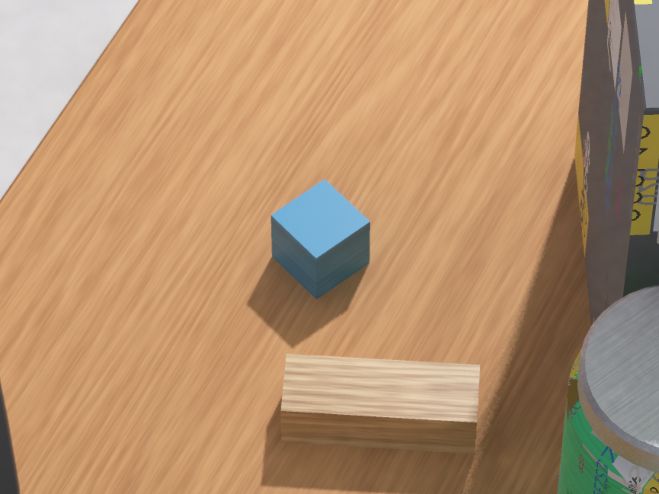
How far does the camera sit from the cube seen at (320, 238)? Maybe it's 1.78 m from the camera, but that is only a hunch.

About 1.41 m

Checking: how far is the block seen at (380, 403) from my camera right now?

About 1.37 m

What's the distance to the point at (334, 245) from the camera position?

About 1.41 m

